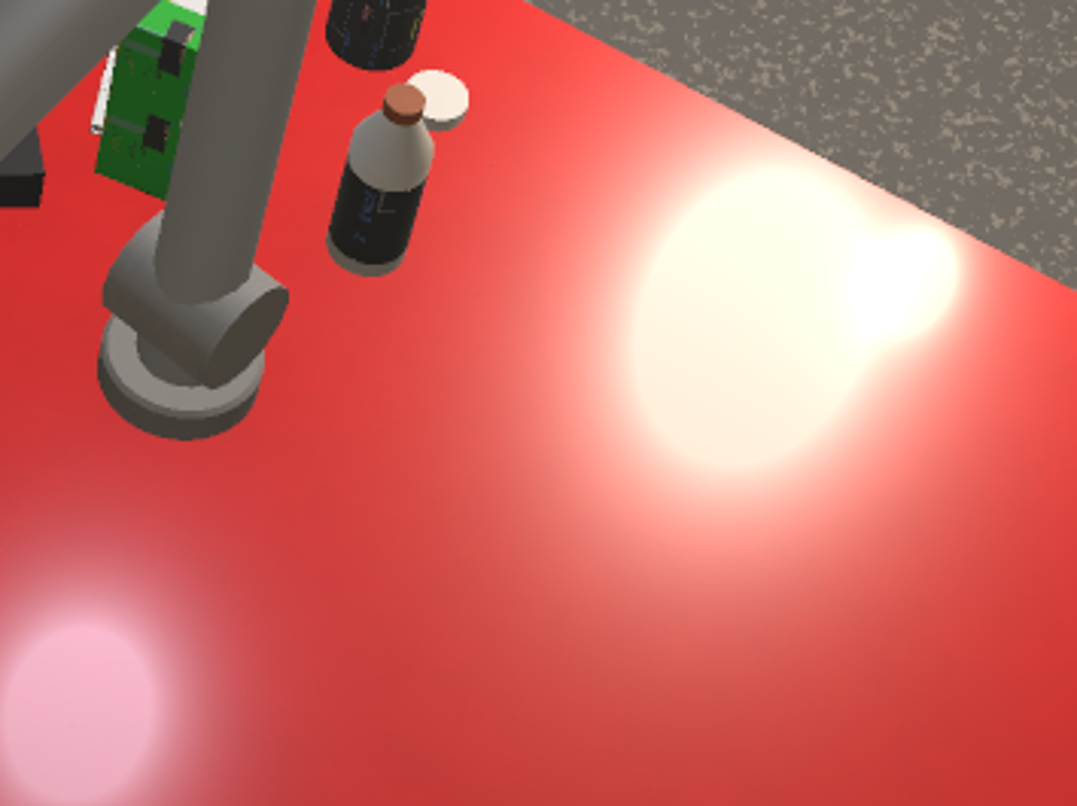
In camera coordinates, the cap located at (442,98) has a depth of 3.02 meters.
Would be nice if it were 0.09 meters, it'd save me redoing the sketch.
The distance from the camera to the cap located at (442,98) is 3.02 meters.
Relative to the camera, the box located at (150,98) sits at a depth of 2.84 meters.
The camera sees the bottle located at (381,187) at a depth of 2.83 meters.
